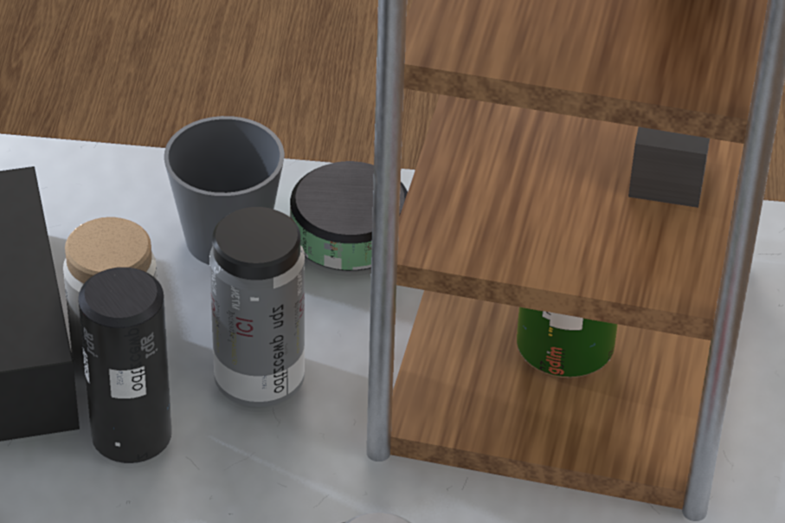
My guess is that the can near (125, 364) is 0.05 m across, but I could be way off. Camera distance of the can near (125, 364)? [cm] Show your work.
Real size: about 5.2 cm
Edge pixels: (85, 368), (167, 361)
Size in the image = sqrt((167 - 85)^2 + (368 - 361)^2) = 82 px
Focal length: about 2450 px
Depth = focal length * real size / size in the image = 2450 * 5.2 / 82 = 155.4 cm
